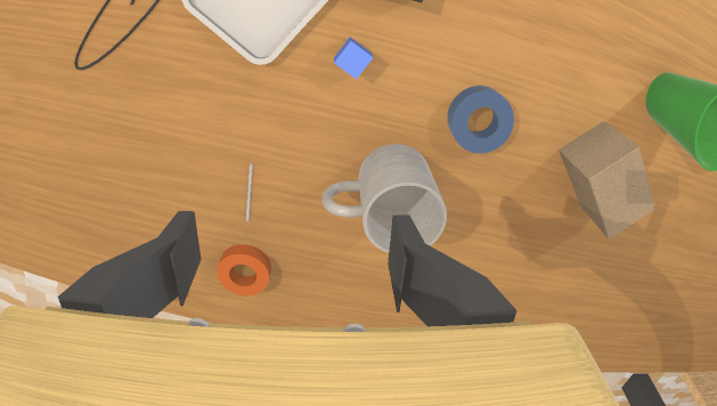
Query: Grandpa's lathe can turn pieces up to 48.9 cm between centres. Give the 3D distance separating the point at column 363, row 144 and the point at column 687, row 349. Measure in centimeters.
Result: 72.8 cm
